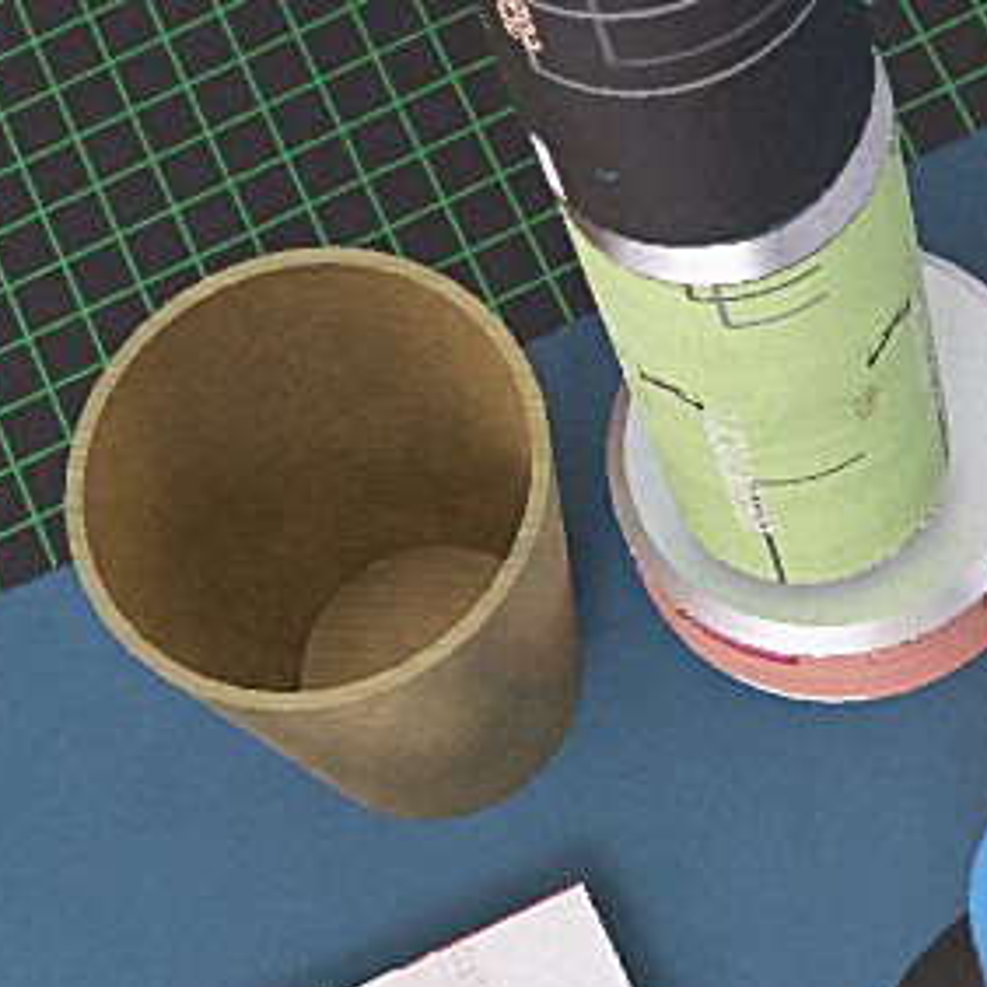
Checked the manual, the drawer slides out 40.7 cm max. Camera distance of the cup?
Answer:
66.5 cm.
